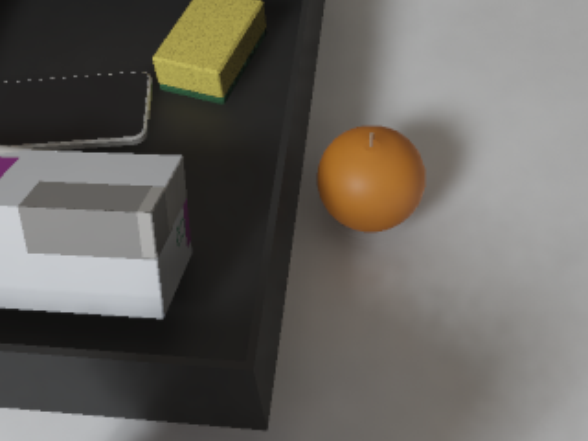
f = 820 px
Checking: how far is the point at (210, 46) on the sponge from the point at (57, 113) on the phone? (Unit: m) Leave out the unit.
0.124
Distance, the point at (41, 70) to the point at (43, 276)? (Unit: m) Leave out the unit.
0.244
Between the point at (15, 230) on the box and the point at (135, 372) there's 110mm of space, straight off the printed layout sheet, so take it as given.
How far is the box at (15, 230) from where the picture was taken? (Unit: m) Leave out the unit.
0.456
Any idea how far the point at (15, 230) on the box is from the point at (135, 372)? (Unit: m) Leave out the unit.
0.11
